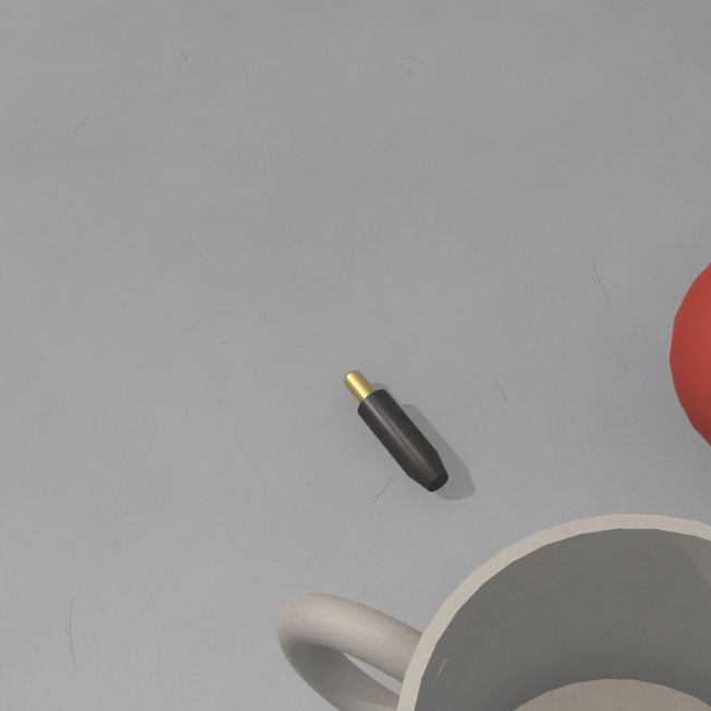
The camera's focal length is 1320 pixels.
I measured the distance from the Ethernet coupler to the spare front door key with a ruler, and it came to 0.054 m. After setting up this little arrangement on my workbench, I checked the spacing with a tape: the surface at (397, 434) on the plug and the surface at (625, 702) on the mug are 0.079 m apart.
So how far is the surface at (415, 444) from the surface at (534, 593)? 0.079 m
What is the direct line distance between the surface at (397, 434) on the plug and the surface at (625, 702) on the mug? 0.079 m
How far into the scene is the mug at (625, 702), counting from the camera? 0.275 m
